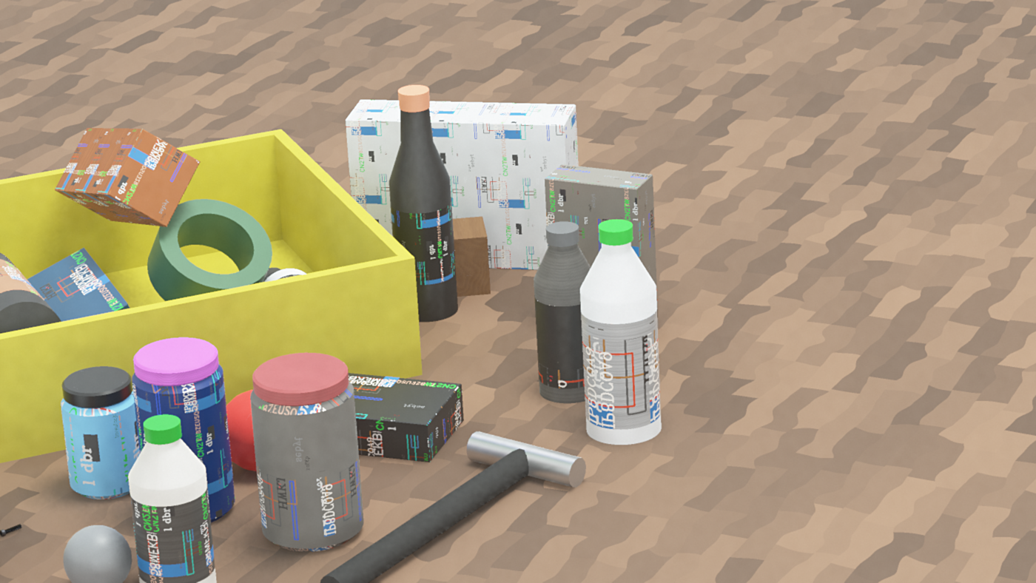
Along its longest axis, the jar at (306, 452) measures 17 centimeters.
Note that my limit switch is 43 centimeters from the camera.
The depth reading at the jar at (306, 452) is 272 centimeters.
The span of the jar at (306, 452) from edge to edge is 9 centimeters.
